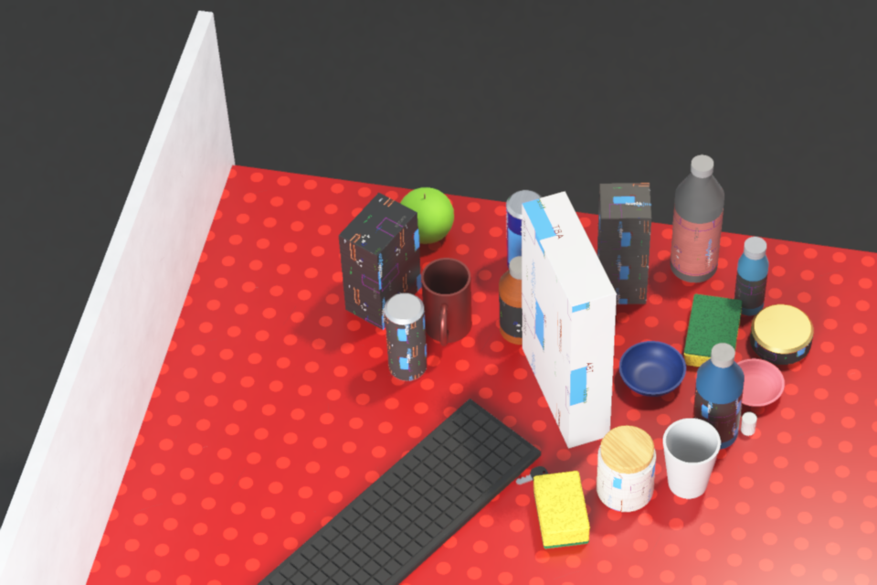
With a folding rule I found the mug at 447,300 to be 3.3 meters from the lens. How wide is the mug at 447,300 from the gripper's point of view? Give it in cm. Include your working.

Distance from the camera ≈ 330.0 cm (as stated)
Endpoints: (423, 303), (471, 300)
Span in pixels = √((471 − 423)² + (303 − 300)²) = 48 px
Focal length ≈ 2360 px
Real span = distance from the camera × span in pixels ÷ focal length = 330.0 × 48 ÷ 2360 = 6.7 cm
